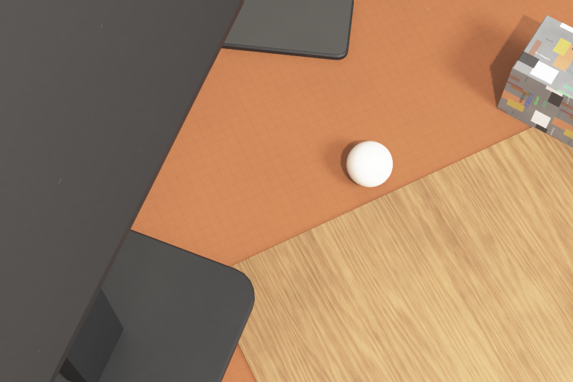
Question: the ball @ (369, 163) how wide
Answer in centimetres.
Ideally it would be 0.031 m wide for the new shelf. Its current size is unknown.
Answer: about 3.9 centimetres

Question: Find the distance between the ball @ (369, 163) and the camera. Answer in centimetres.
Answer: about 82.5 centimetres

